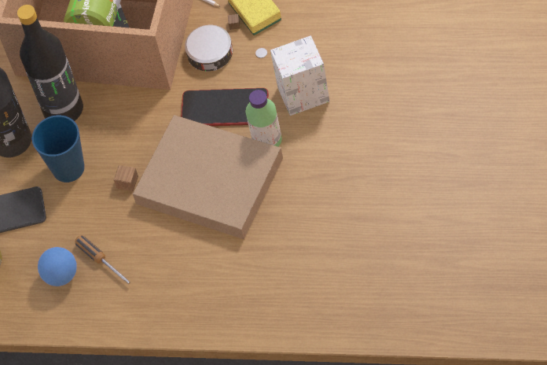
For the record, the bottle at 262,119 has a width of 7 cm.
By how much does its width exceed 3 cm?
4 cm
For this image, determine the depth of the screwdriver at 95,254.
424 cm
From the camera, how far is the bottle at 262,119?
424 cm
